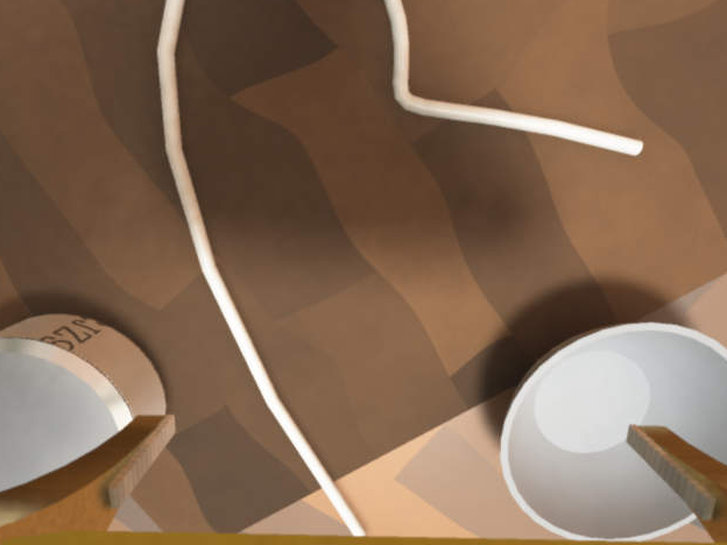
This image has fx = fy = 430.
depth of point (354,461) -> 21 cm.
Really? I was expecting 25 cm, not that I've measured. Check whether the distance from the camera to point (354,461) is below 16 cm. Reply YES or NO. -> NO.
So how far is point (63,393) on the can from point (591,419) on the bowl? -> 23 cm.
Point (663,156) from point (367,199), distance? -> 12 cm.
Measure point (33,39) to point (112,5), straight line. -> 3 cm.
